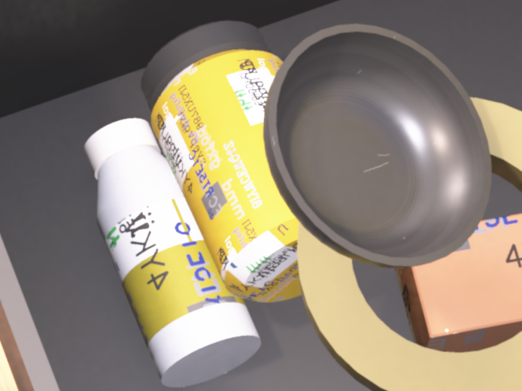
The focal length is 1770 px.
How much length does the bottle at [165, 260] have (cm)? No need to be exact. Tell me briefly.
About 11cm, I think.

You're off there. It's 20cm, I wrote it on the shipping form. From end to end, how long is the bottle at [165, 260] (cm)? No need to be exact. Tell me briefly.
20cm end to end.

